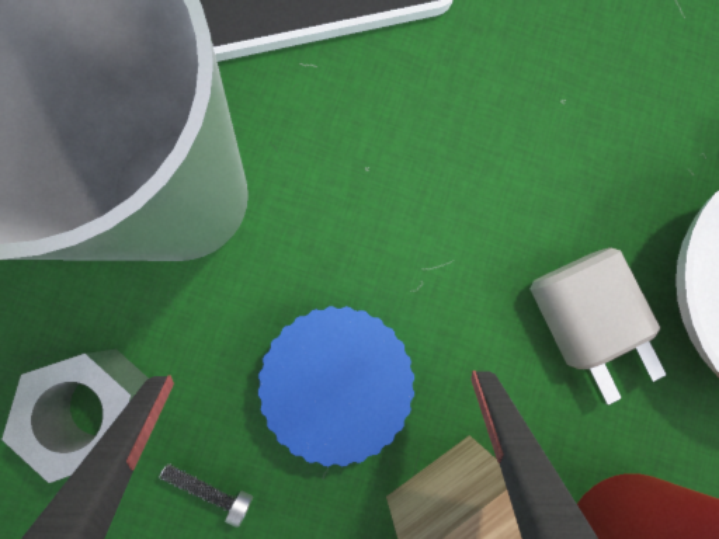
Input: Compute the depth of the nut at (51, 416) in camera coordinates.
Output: approx. 14.7 cm
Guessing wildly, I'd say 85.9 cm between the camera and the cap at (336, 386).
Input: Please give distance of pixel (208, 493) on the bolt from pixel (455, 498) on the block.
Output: approx. 9.2 cm
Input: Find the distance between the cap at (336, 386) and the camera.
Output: approx. 15 cm
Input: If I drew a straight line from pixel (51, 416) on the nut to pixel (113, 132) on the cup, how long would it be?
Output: approx. 10.9 cm
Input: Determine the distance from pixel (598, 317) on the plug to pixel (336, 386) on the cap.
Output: approx. 10.7 cm
